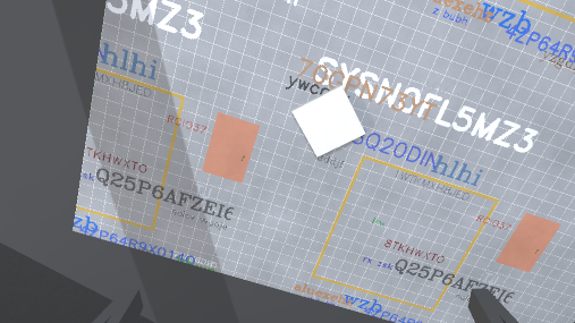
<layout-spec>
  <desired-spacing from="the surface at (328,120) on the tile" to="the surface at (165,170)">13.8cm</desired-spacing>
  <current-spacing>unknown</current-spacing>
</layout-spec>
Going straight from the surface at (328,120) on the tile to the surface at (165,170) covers 15.3cm.
